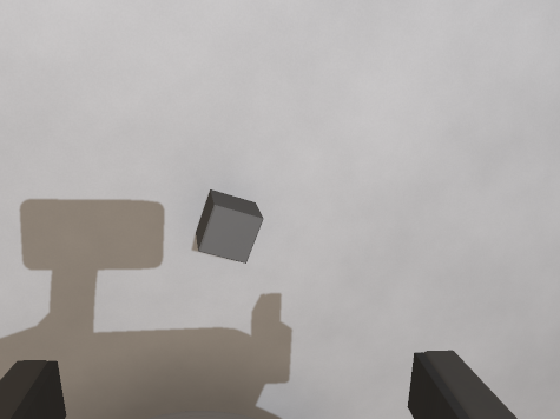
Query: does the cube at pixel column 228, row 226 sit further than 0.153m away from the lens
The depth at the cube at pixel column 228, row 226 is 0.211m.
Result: yes
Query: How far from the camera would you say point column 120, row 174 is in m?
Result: about 0.216m
